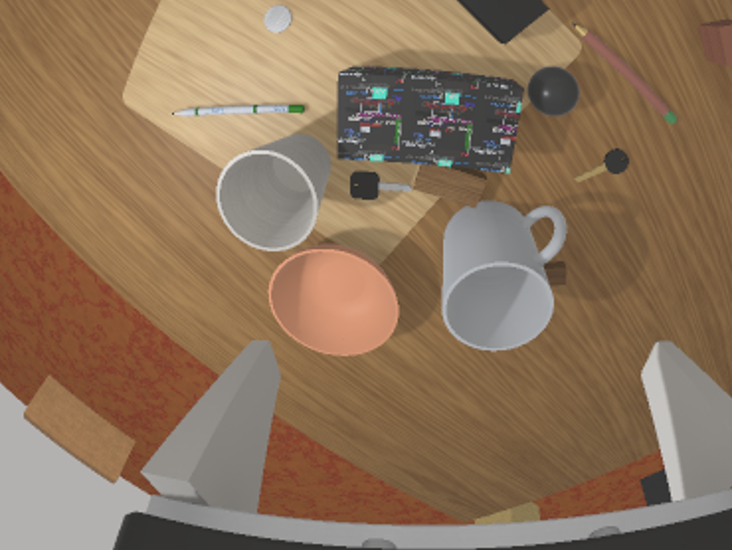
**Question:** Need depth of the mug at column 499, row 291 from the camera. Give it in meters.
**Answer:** 0.395 m

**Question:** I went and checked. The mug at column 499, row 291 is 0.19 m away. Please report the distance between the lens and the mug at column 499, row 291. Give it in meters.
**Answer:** 0.19 m

